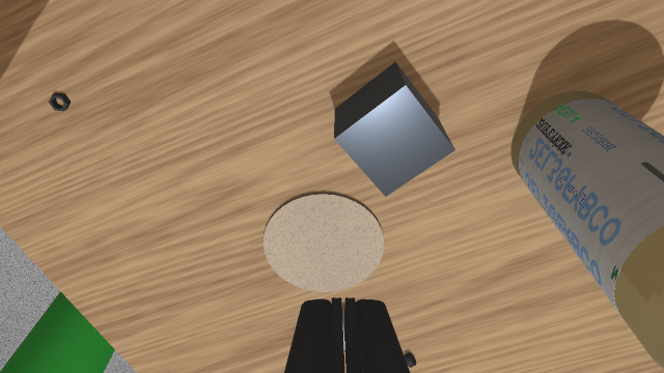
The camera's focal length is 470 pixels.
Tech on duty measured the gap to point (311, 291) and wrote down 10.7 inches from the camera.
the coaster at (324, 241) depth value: 9.9 inches
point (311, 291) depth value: 10.7 inches
